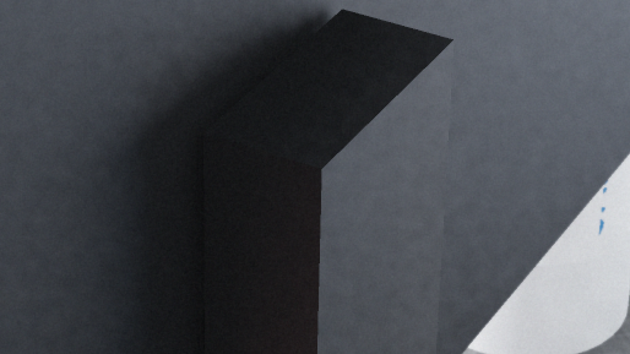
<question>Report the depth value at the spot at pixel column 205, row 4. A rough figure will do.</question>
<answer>45 centimetres</answer>
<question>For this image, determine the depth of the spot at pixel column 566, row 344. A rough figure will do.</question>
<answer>87 centimetres</answer>
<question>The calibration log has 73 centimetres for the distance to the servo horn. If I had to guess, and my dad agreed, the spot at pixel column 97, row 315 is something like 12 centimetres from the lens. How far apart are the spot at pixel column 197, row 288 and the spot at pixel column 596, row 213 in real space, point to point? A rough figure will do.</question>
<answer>38 centimetres</answer>
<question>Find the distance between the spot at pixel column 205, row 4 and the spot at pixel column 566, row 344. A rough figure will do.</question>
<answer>44 centimetres</answer>
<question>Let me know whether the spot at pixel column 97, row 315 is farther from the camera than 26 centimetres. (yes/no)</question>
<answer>yes</answer>
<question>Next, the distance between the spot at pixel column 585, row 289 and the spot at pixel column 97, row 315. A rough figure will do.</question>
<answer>43 centimetres</answer>
